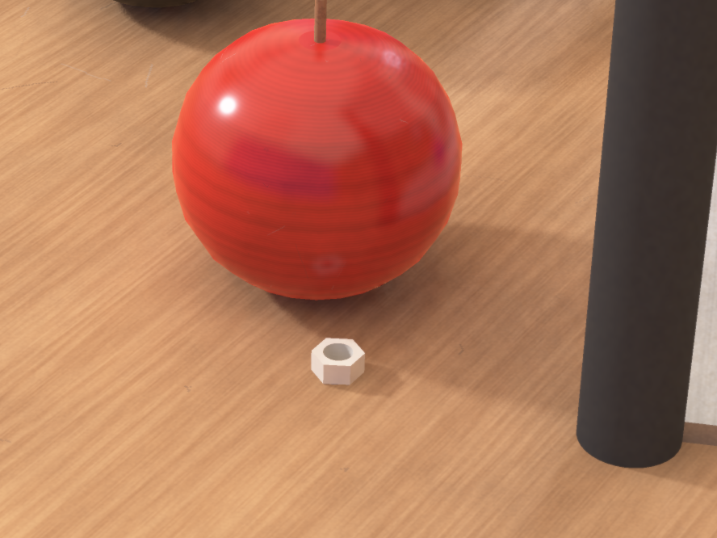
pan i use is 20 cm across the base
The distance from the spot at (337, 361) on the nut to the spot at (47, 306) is 6.8 cm.
